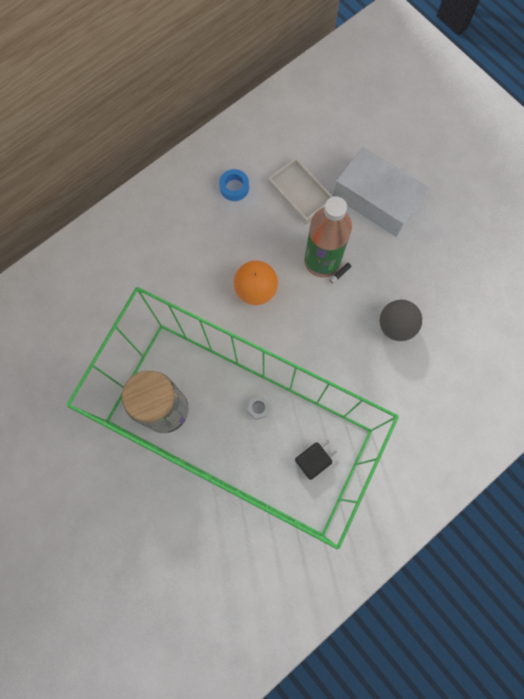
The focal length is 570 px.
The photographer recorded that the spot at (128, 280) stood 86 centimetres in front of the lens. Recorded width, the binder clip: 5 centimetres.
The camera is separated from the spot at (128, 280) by 86 centimetres.
